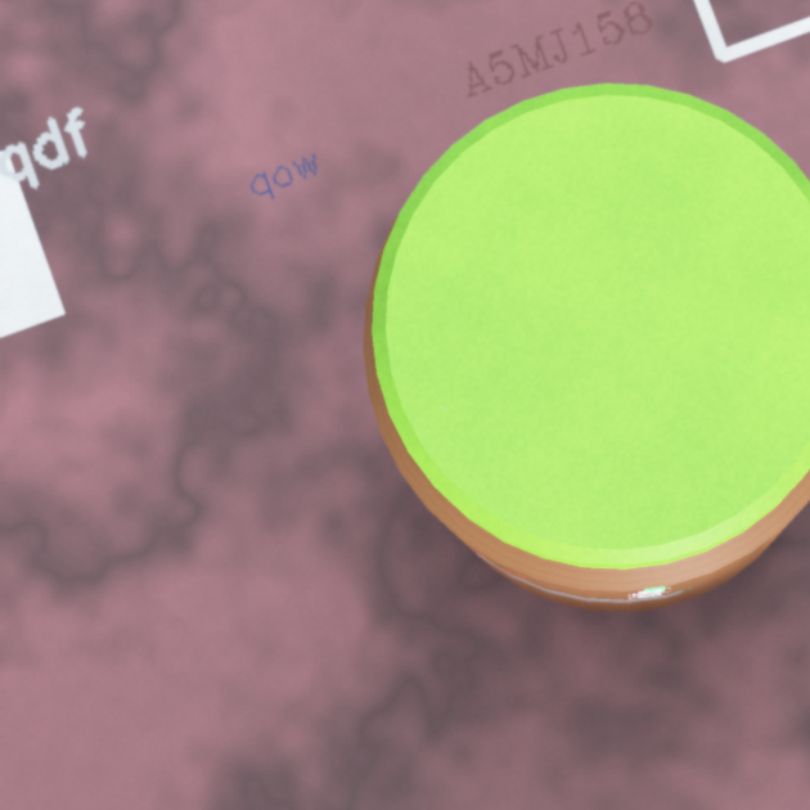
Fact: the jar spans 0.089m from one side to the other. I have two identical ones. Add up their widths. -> 0.178m.
